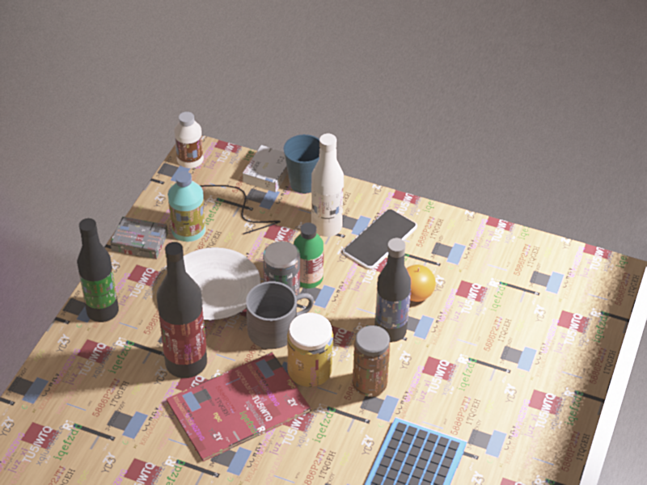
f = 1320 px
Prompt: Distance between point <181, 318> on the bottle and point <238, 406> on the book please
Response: roughly 0.2 meters

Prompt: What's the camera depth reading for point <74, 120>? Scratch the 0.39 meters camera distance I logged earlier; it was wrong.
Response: roughly 3.77 meters

